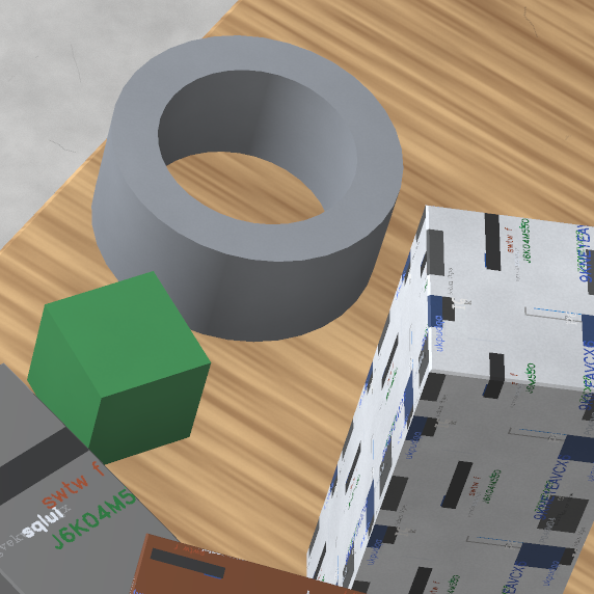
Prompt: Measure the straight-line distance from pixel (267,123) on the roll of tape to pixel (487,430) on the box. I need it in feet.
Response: 1

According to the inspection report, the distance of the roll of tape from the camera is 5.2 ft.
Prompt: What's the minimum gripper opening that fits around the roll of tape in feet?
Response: 0.4

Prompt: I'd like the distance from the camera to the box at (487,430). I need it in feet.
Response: 4.3

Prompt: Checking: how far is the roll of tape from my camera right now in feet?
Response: 5.2

